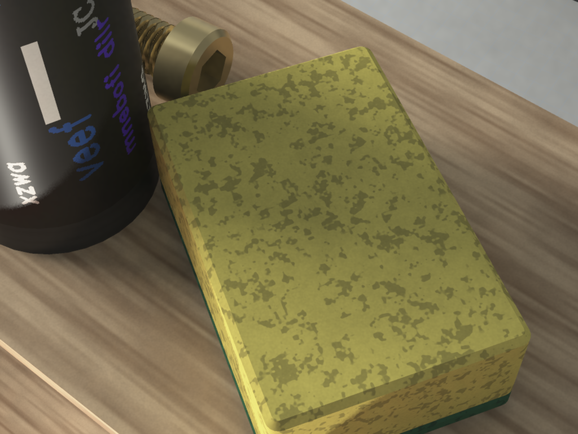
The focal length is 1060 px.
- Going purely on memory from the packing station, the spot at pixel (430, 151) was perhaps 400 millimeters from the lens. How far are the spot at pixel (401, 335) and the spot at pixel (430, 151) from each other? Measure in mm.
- 103 millimeters.
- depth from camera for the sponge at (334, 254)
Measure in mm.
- 293 millimeters.
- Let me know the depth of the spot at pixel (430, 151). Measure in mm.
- 364 millimeters.
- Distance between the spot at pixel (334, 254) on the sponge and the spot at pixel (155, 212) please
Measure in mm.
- 82 millimeters.
